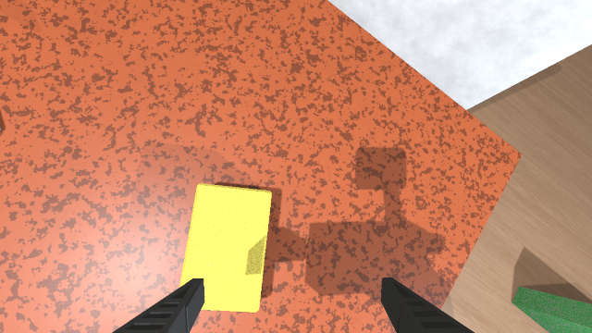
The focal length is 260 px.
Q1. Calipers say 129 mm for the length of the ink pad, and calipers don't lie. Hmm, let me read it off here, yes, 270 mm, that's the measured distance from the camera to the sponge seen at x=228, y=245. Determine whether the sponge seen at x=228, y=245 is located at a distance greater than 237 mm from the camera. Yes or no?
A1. yes

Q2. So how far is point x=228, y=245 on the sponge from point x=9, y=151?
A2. Taking depth into account, point x=228, y=245 on the sponge and point x=9, y=151 are 268 mm apart.

